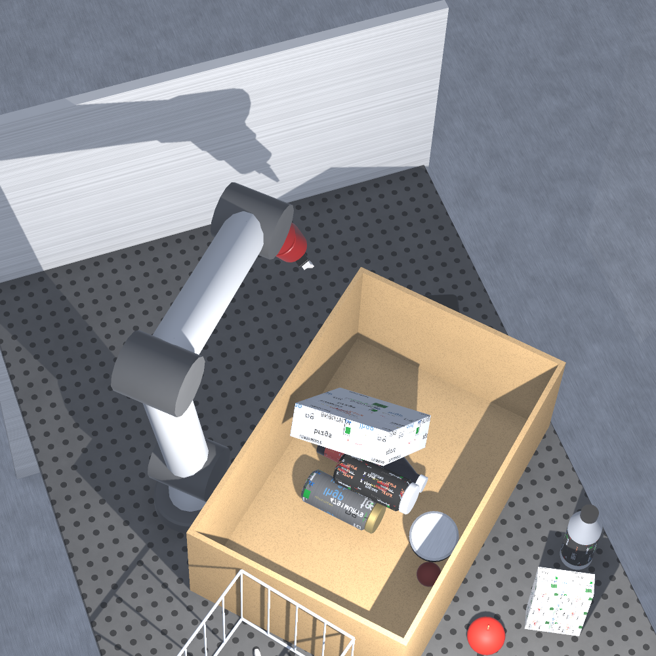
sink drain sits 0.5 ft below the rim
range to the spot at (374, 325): 11.4 ft
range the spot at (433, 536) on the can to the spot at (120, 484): 1.9 ft
